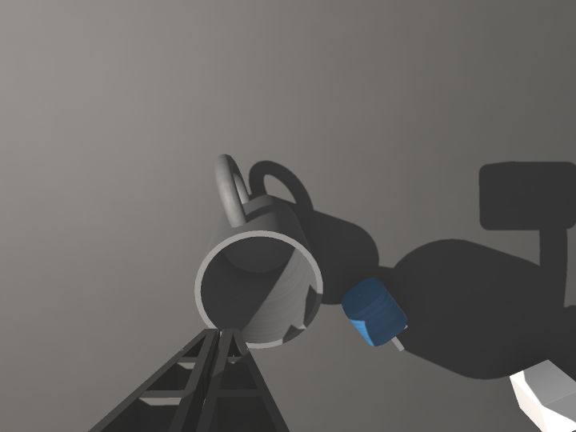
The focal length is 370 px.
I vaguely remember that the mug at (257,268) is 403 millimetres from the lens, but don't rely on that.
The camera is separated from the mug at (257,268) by 291 millimetres.
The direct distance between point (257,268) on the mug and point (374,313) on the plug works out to 95 millimetres.
